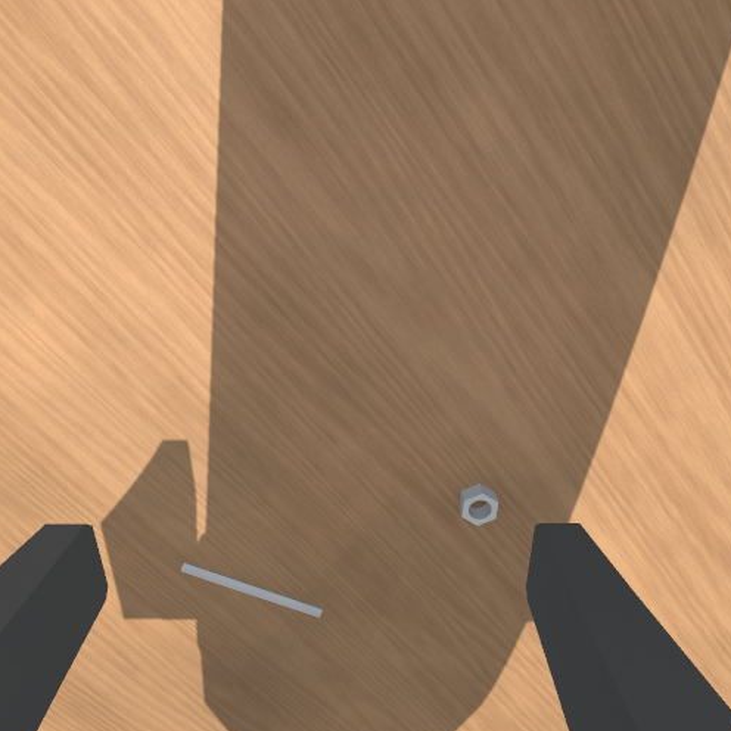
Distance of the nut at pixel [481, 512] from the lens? Around 15.6 centimetres.
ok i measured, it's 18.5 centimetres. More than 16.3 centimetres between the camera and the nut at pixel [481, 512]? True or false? True.
